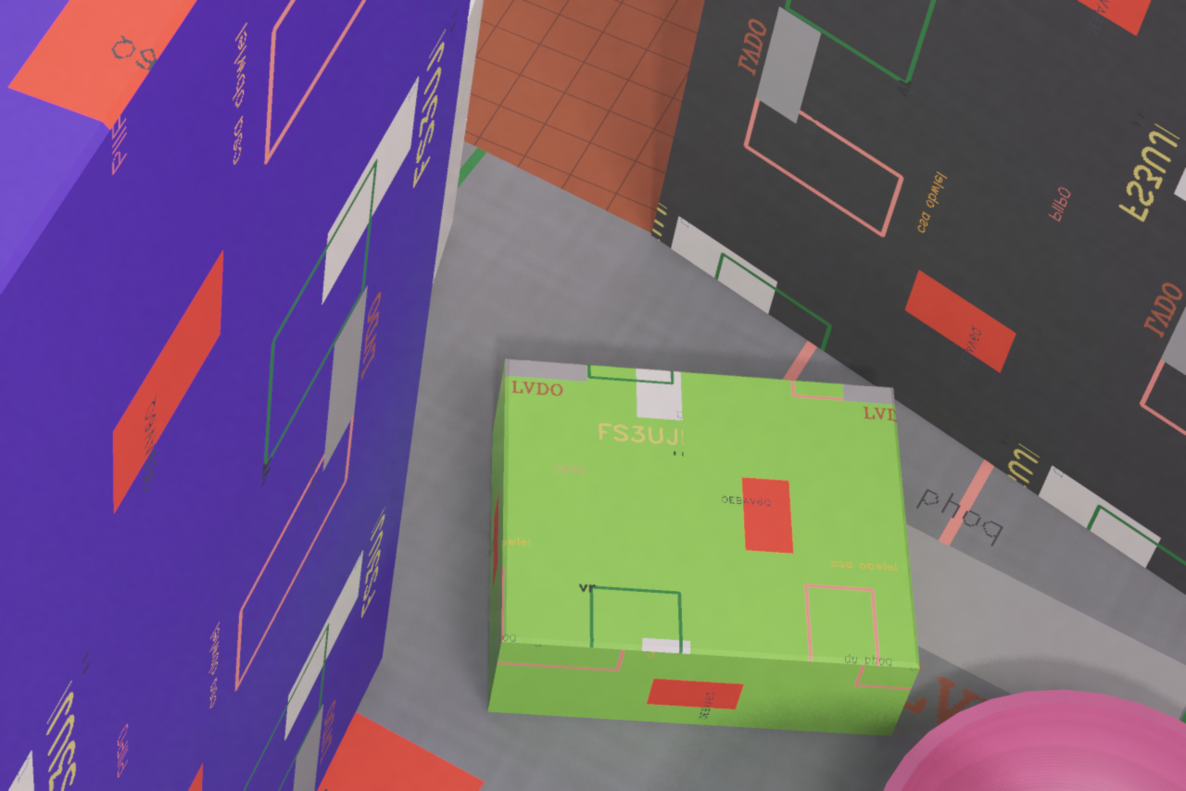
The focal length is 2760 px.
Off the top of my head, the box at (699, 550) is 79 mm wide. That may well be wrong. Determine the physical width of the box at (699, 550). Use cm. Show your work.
Distance from the camera ≈ 55.7 cm
Edges: (491, 534), (909, 560)
Size in the image = √((909 - 491)² + (560 - 534)²) = 419 px
Physical size = distance from the camera × size in the image / focal length = 55.7 × 419 / 2760 = 8.5 cm
